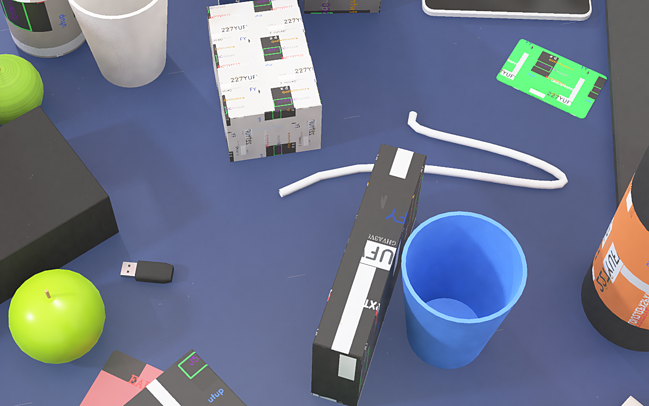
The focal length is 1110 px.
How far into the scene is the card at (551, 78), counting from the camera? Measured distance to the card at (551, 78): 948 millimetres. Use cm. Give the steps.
Depth = 94.8 cm (from the question)
There's nothing to calculate: the depth is 94.8 cm.
